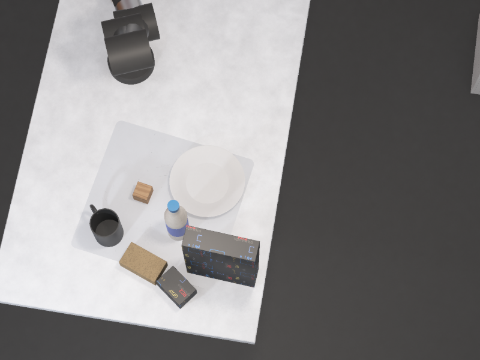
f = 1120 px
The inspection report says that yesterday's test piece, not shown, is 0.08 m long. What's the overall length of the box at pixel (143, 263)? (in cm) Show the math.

Distance: about 295.2 cm
Edge pixels: (124, 252), (162, 274)
Size in the image = sqrt((162 - 124)^2 + (274 - 252)^2) = 44 px
Actual size = distance * size in the image / focal length = 295.2 * 44 / 1120 = 11.6 cm
